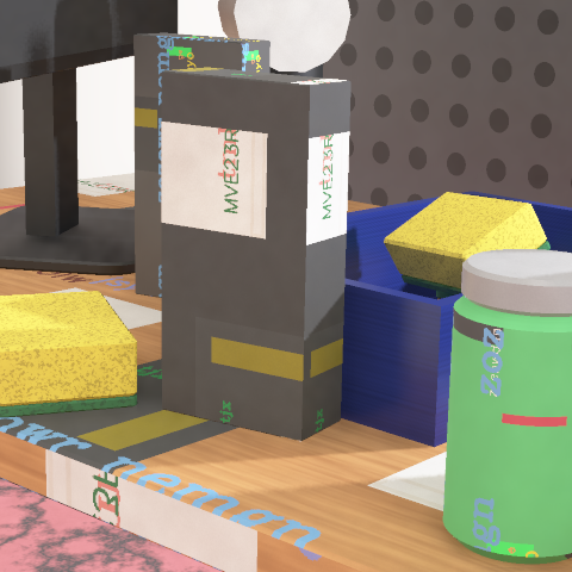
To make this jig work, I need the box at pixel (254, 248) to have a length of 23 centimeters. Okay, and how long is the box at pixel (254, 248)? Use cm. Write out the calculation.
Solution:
Depth ≈ 69.3 cm
Edges: (245, 427), (256, 71)
Size in pixels = √((256 - 245)² + (427 - 71)²) = 356 px
Focal length ≈ 1350 px
Real size = depth · size in pixels / focal length = 69.3 · 356 / 1350 = 18.3 cm
